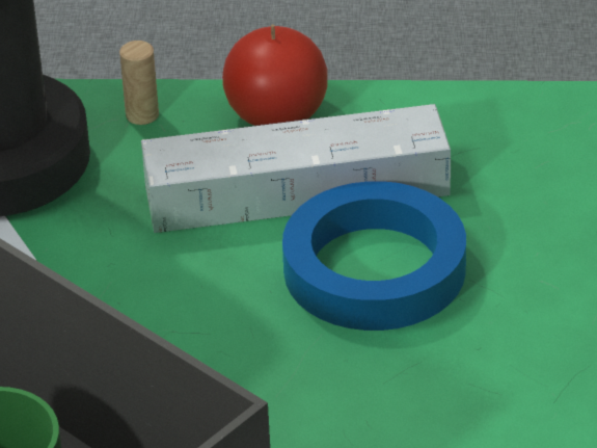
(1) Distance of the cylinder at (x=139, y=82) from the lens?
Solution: 1.61 m.
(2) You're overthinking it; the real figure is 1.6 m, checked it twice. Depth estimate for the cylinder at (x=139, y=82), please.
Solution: 1.6 m.
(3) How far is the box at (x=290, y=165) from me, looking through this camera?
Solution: 1.52 m.
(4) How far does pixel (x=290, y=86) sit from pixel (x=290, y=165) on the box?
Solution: 0.07 m.
